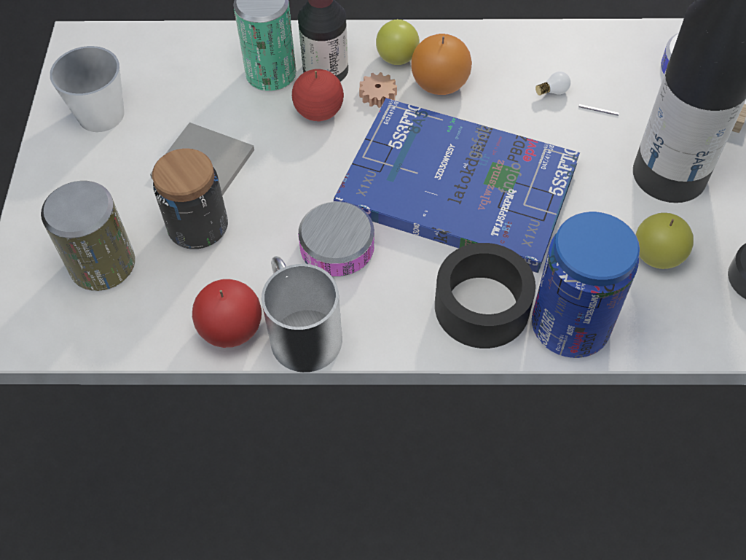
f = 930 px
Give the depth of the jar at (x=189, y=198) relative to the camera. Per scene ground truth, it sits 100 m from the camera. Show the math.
100 m can't be right, so I'll go by the picture.
Actual span: about 11.4 cm
Endpoints: (174, 150), (206, 246)
Span in the image = sqrt((206 - 174)^2 + (246 - 150)^2) = 101 px
Distance = focal length * actual span / span in the image = 930 * 11.4 / 101 = 105.0 cm
